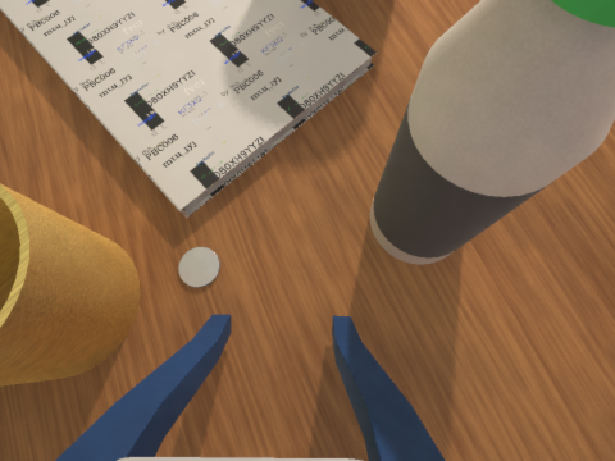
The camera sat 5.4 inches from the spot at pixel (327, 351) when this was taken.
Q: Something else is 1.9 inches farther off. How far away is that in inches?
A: 7.3 inches
